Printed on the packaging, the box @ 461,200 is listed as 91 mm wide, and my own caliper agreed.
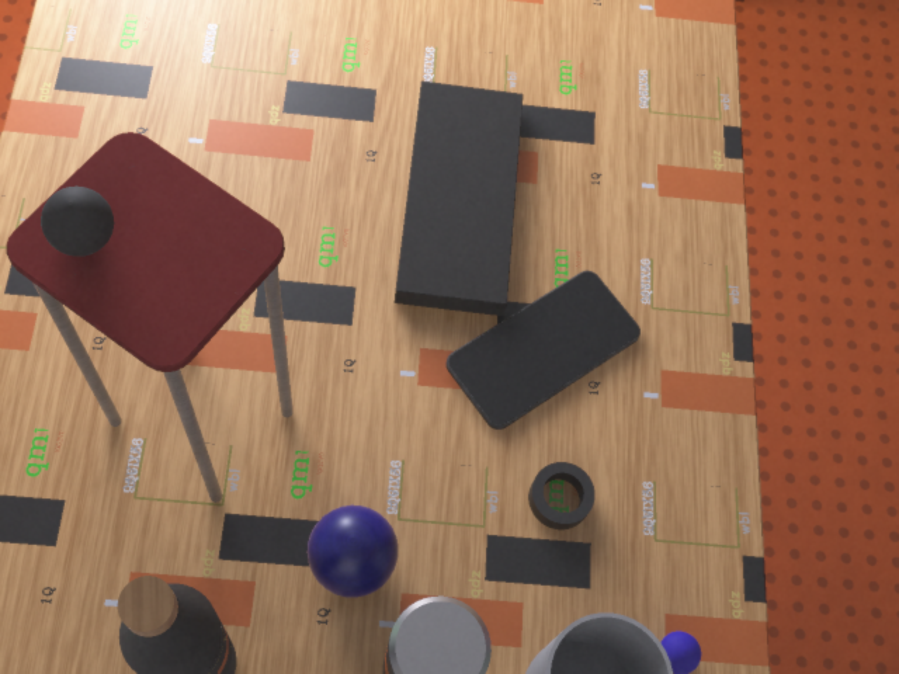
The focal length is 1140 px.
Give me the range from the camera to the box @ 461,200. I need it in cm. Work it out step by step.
True size = 9.1 cm (as stated)
Edge pixels: (408, 192), (514, 204)
Apparent size = sqrt((514 - 408)**2 + (204 - 192)**2) = 107 px
Distance from the camera = focal length * true size / apparent size = 1140 * 9.1 / 107 = 97.0 cm
